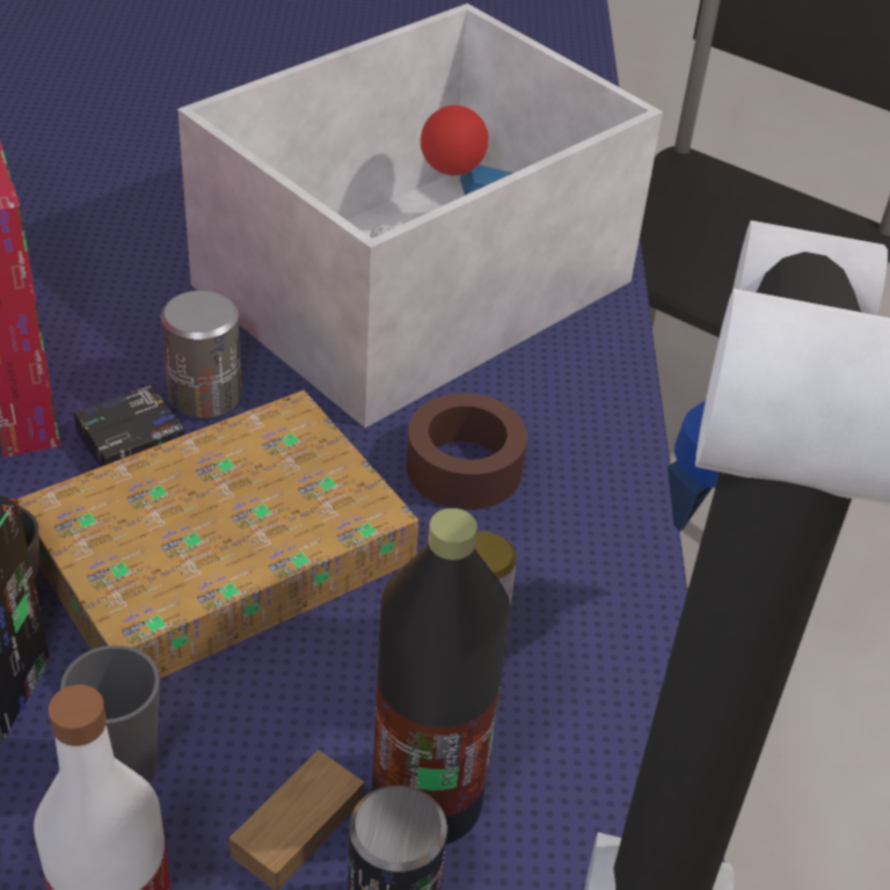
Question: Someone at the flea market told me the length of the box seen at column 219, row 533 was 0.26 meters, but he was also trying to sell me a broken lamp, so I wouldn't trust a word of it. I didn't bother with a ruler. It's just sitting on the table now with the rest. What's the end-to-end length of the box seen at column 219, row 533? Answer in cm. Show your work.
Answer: Depth ≈ 125.3 cm
Endpoints: (61, 601), (366, 461)
Size in pixels = √((366 − 61)² + (601 − 461)²) = 336 px
Focal length ≈ 1420 px
Physical size = depth × size in pixels ÷ focal length = 125.3 × 336 ÷ 1420 = 29.6 cm
